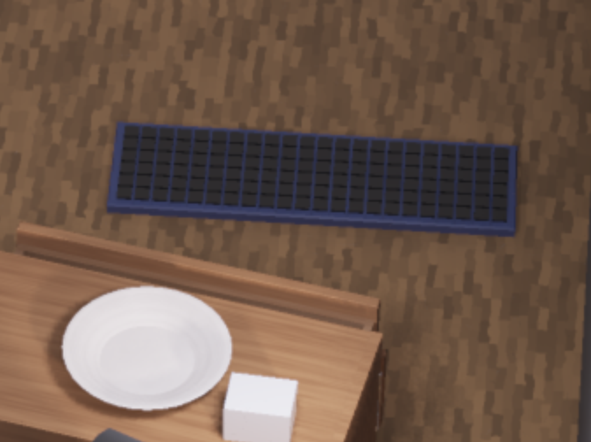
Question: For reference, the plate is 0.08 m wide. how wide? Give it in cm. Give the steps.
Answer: Real size = 8.0 cm, as given
No estimate is needed, so the answer is 8.0 cm.
